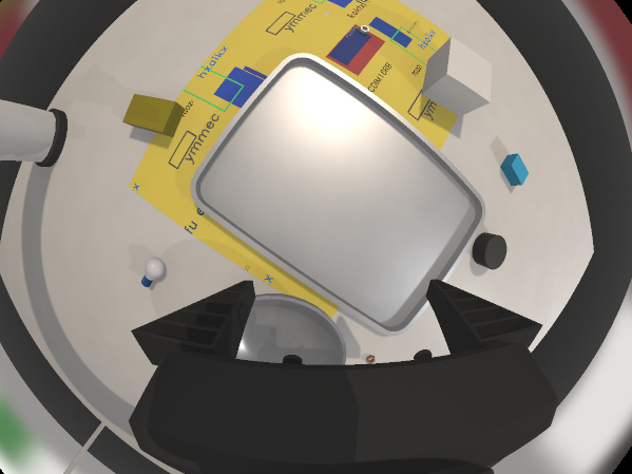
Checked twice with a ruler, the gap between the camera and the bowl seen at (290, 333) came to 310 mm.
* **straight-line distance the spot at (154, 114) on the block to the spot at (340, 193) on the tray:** 262 mm
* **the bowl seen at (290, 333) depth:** 310 mm
